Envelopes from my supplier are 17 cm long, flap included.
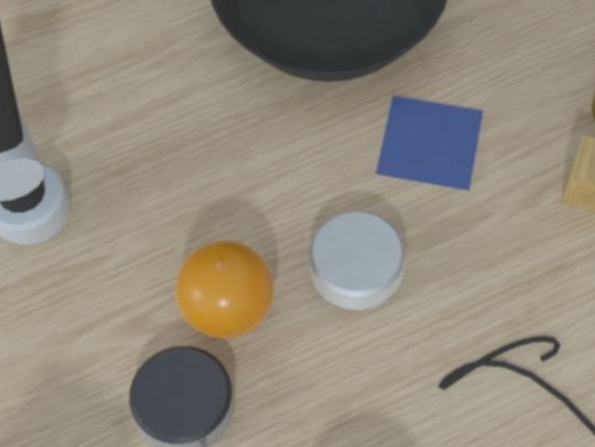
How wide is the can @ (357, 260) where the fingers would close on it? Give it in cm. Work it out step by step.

Depth: about 93.7 cm
Edges: (309, 260), (404, 260)
Span in pixels = 404 - 309 = 95 px
Focal length: about 1080 px
Real span = depth * span in pixels / focal length = 93.7 * 95 / 1080 = 8.2 cm
